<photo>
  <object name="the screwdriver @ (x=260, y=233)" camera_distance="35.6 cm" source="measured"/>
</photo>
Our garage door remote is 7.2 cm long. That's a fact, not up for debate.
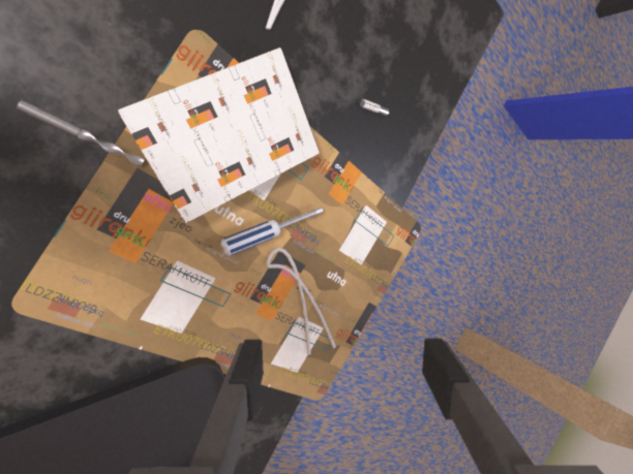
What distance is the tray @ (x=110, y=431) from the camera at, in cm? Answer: 34.4
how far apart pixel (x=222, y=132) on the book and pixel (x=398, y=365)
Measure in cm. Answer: 172.8
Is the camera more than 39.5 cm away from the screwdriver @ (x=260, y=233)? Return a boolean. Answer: false
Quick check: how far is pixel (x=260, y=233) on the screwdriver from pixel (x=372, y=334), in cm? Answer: 138.4
